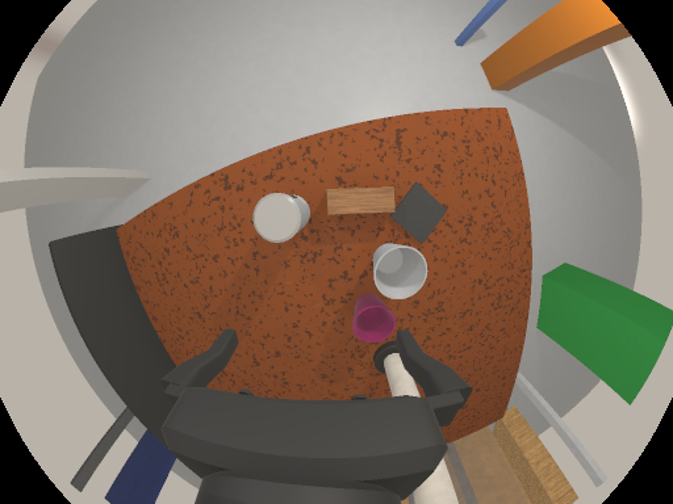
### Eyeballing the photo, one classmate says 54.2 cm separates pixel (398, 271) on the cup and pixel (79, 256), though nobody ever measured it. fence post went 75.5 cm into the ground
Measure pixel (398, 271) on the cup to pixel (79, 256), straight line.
I get 70.7 cm.

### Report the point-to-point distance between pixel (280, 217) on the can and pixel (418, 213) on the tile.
I get 25.4 cm.

